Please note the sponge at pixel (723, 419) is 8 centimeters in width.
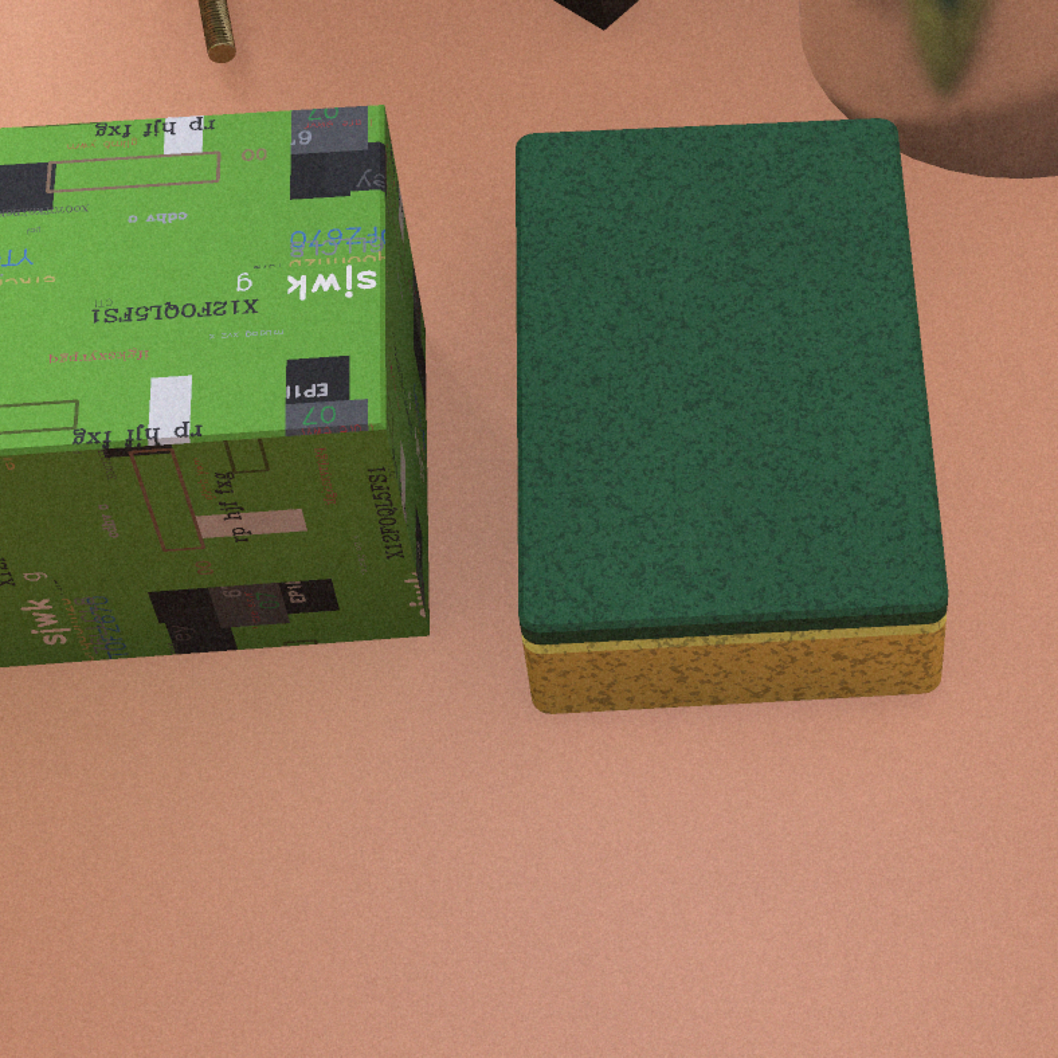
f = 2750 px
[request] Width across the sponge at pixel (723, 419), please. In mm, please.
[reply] 80 millimetres
